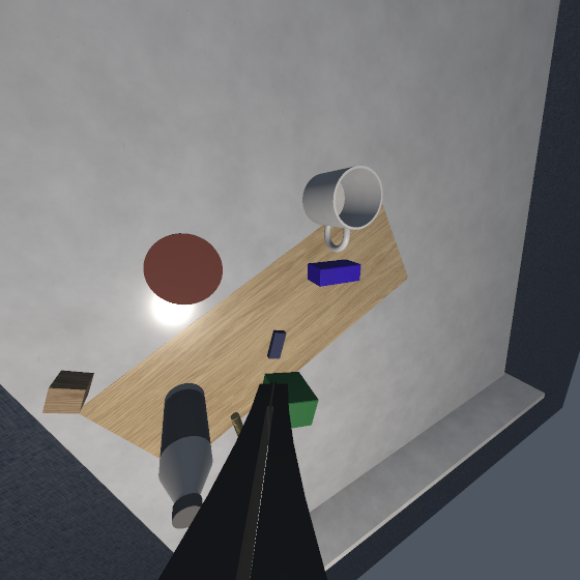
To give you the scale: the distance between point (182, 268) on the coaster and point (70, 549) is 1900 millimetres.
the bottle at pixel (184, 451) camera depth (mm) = 250
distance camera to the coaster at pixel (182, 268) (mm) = 294
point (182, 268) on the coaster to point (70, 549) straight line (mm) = 1900
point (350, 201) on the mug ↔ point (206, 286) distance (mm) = 222
